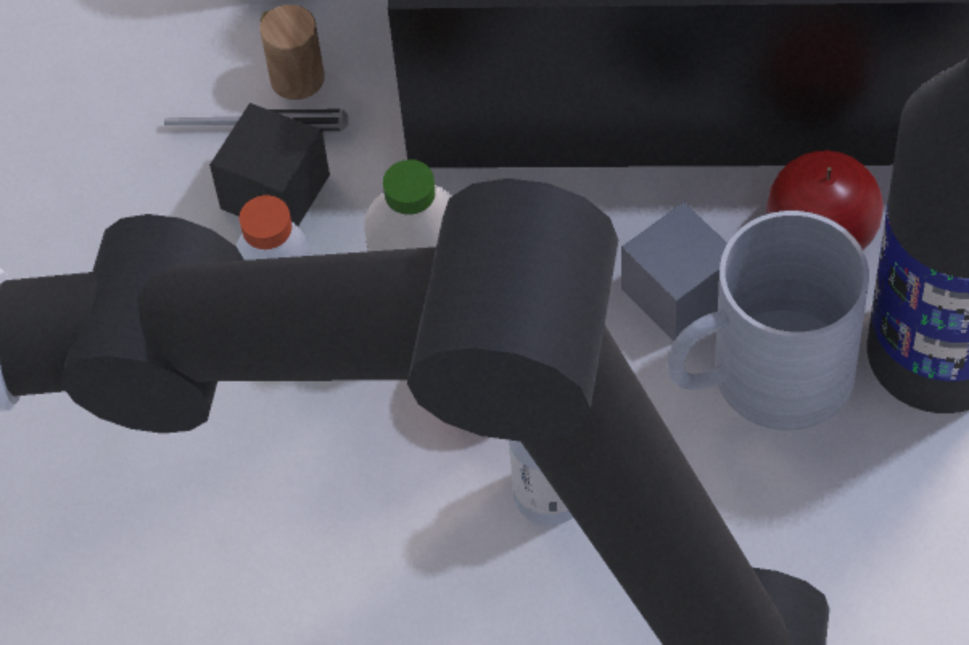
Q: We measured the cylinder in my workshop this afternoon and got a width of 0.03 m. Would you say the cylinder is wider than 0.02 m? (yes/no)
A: Yes.
